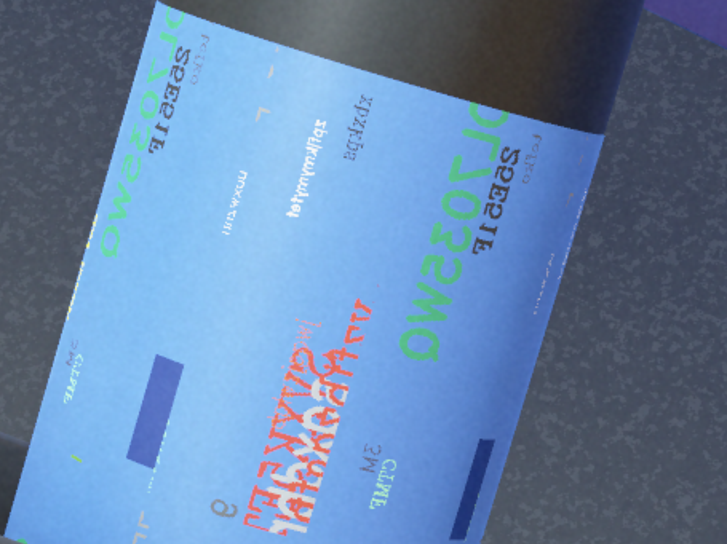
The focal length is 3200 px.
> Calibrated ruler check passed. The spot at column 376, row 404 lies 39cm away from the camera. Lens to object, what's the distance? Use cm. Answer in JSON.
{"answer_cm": 39}
